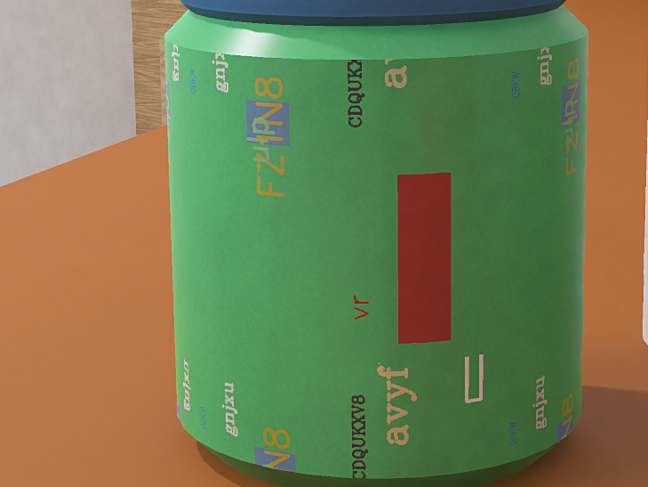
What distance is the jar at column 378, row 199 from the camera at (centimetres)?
29.2
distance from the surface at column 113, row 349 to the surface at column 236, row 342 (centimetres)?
9.9
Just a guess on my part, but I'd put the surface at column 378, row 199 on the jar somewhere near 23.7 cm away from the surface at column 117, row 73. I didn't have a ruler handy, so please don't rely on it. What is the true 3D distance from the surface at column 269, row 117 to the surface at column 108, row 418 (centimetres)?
9.2
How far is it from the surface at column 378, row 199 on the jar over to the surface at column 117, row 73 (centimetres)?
427.1
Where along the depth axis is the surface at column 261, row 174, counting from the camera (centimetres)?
29.7
